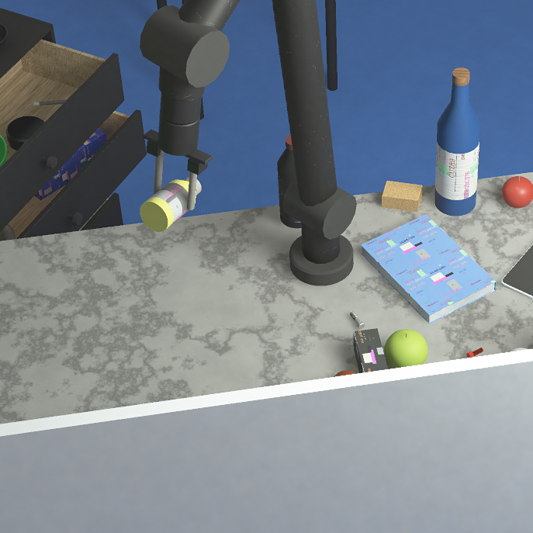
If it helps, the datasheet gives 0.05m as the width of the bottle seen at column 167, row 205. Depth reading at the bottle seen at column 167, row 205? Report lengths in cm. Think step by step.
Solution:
Physical size ≈ 5.0 cm (as stated)
Opposite edges: (159, 191), (179, 216)
Size in the image = sqrt((179 - 159)^2 + (216 - 191)^2) = 32 px
Focal length ≈ 1610 px
Distance = focal length * physical size / size in the image = 1610 * 5.0 / 32 = 251.6 cm
